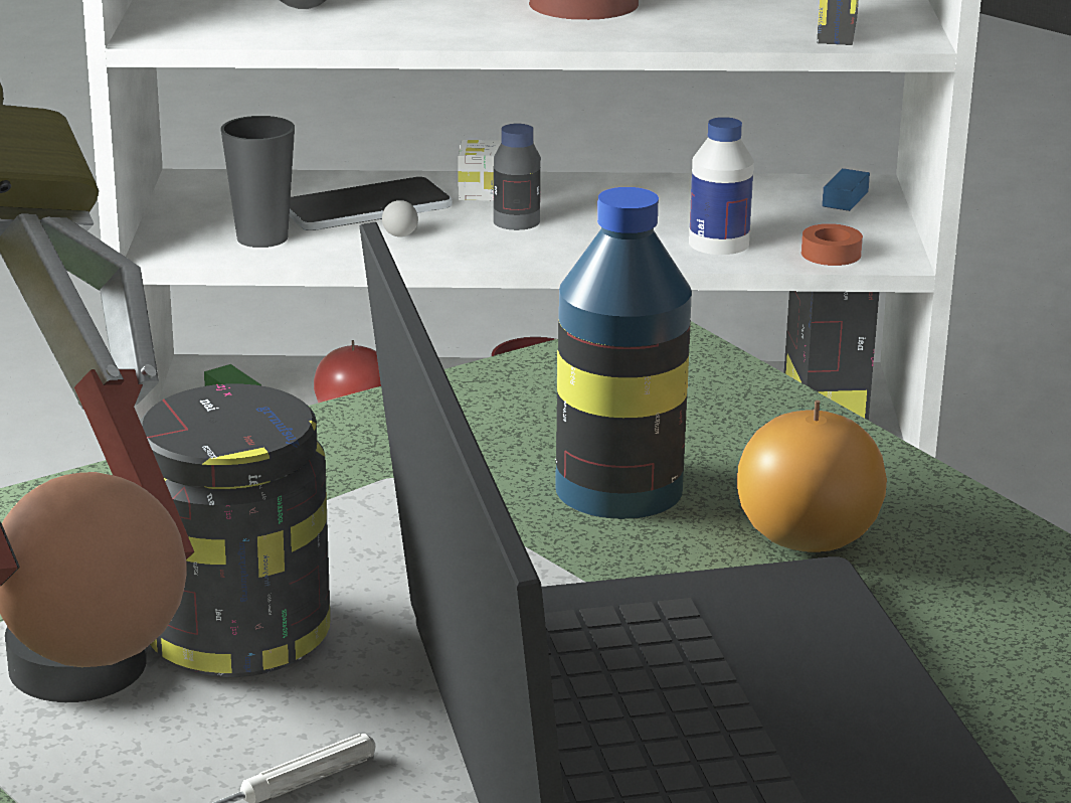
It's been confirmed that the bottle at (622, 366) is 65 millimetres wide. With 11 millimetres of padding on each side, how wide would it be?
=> That comes to 87 millimetres.
